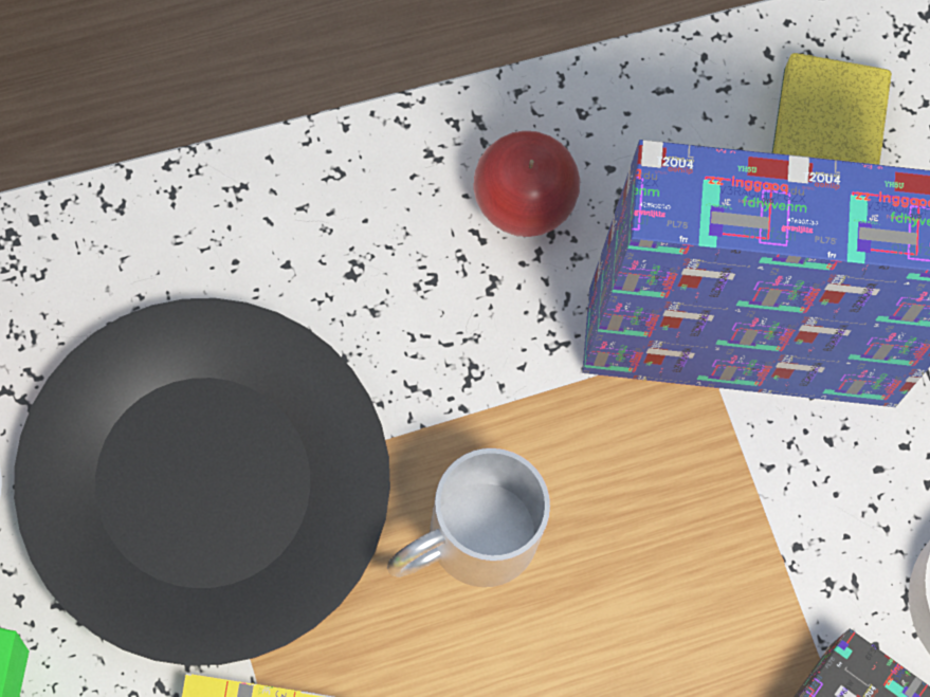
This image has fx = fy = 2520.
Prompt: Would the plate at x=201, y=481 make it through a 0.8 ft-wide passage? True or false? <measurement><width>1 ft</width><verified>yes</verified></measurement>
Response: false

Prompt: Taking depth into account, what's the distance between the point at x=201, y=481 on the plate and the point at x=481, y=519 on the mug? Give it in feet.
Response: ~0.8 ft

